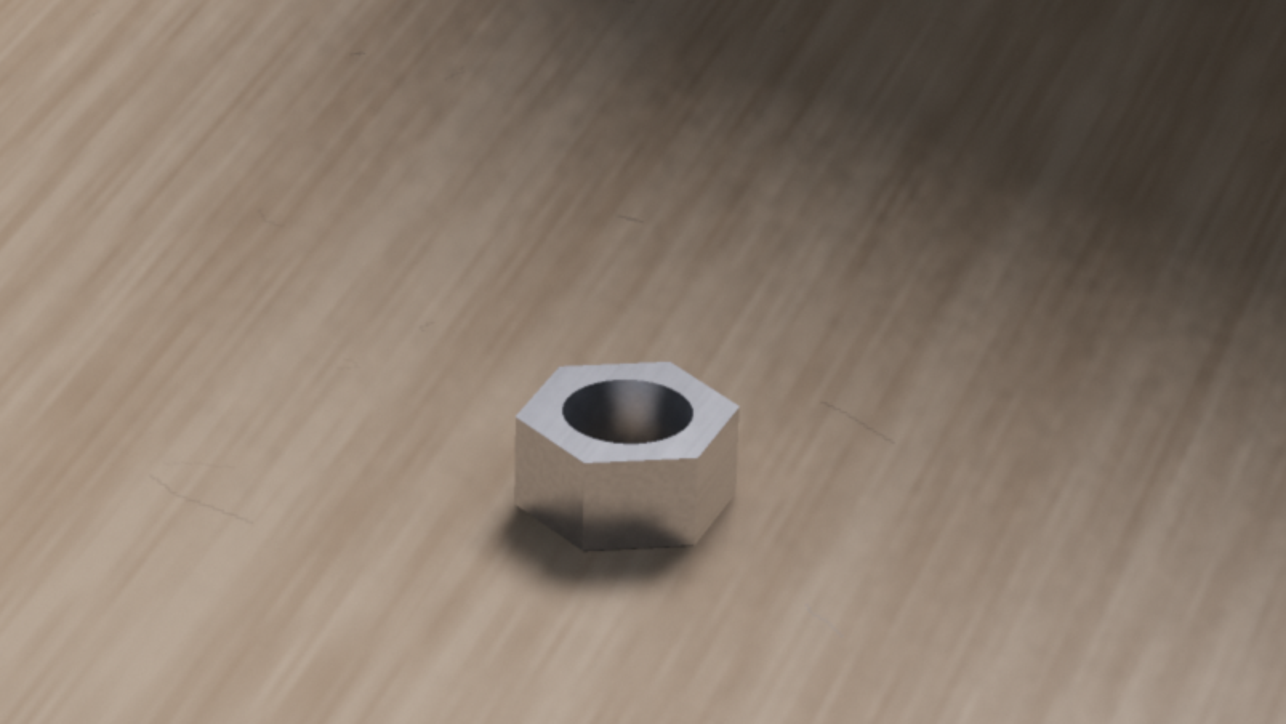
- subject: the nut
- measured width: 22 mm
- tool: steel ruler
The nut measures 22 mm across.
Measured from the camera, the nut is 544 mm away.
